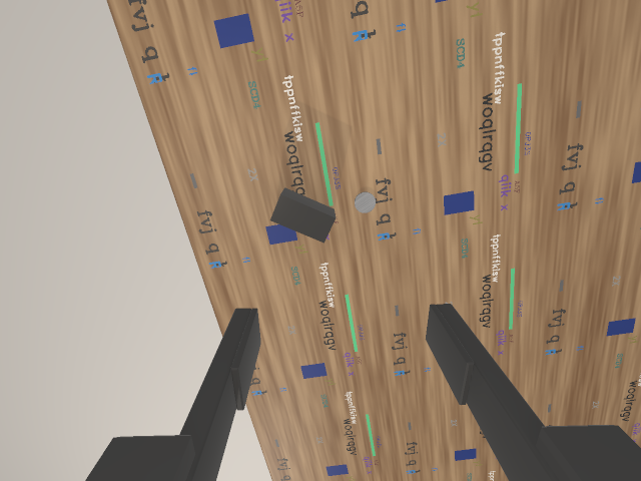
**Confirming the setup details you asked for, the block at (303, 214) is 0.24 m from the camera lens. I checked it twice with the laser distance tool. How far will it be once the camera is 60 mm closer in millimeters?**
180 mm

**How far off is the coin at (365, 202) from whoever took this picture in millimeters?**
approx. 265 mm

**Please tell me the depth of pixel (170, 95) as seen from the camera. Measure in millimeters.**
approx. 239 mm

